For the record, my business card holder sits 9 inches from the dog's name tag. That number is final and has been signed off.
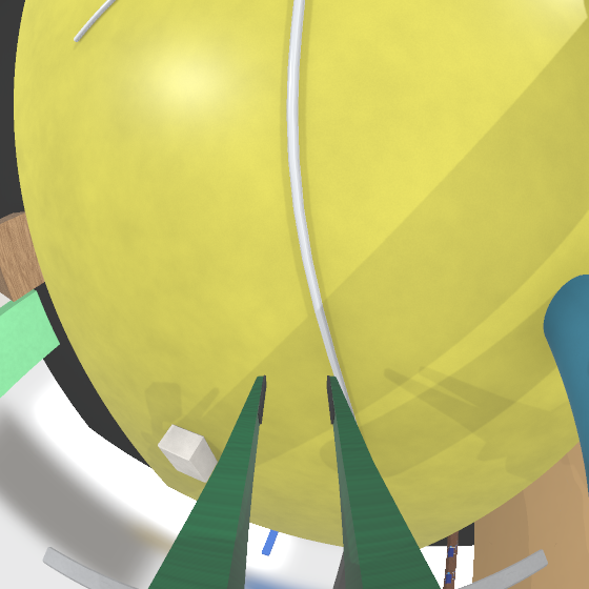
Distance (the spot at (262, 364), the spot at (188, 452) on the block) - 8 inches.
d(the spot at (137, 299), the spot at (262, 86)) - 8 inches.
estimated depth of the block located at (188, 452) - 11 inches.
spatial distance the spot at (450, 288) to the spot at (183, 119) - 7 inches.
